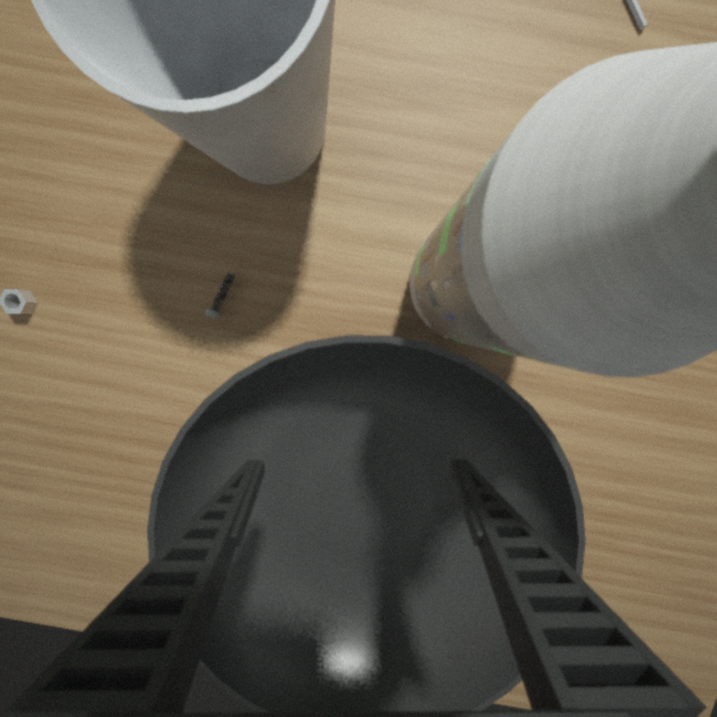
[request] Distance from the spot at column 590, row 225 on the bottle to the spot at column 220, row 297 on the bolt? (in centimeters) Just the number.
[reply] 17
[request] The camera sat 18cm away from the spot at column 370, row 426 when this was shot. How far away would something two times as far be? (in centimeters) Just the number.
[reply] 36
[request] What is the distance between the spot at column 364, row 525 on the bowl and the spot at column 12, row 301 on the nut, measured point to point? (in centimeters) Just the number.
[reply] 23
